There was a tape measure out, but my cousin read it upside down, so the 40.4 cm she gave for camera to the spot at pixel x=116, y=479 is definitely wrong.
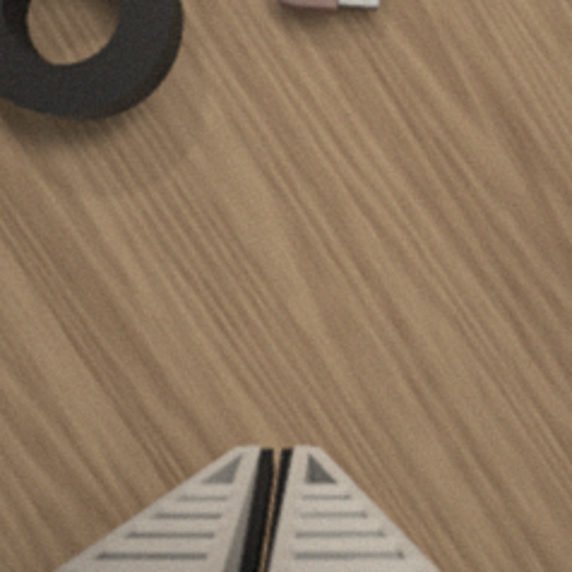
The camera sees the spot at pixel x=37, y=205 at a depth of 24.8 cm.
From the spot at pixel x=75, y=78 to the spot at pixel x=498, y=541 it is 18.4 cm.
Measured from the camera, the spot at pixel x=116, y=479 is 25.6 cm away.
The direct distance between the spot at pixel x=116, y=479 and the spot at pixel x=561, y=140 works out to 16.8 cm.
